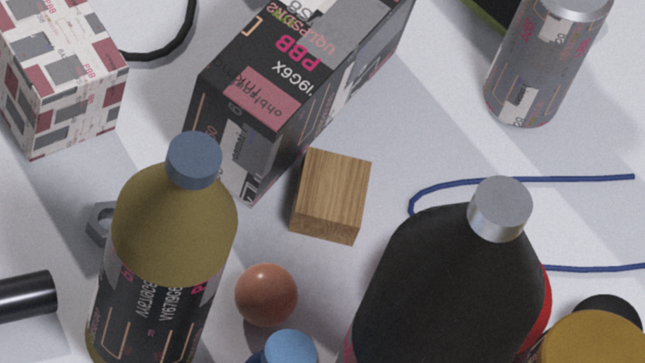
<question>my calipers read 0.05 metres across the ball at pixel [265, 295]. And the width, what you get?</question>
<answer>0.05 metres</answer>
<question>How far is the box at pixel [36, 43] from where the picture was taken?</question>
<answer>1.89 metres</answer>
